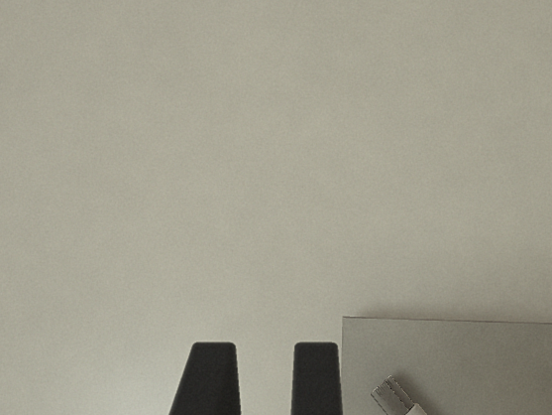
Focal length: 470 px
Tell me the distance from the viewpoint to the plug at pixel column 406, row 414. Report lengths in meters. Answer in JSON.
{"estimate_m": 0.191}
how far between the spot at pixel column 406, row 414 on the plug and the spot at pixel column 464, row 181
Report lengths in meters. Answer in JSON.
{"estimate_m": 0.125}
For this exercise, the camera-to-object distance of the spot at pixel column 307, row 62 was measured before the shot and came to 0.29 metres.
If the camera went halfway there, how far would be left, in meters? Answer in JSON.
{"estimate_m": 0.145}
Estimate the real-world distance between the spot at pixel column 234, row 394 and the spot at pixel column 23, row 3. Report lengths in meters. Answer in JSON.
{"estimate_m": 0.365}
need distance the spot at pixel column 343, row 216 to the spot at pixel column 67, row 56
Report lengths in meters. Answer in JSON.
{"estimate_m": 0.223}
